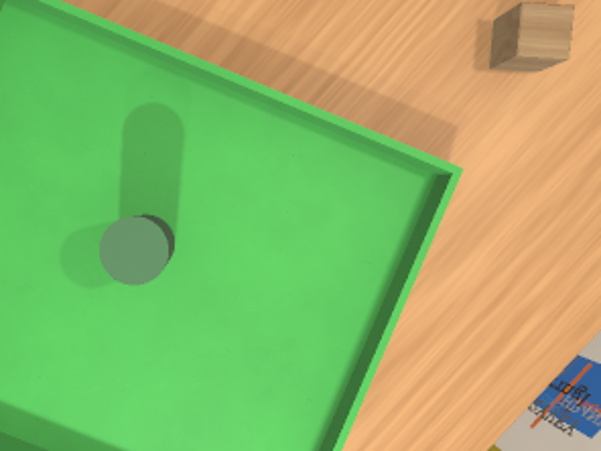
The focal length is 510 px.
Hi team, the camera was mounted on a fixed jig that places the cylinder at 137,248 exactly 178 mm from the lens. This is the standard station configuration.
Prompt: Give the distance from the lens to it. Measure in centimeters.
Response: 17.8 cm.

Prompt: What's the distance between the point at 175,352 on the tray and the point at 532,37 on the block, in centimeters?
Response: About 19.4 cm.

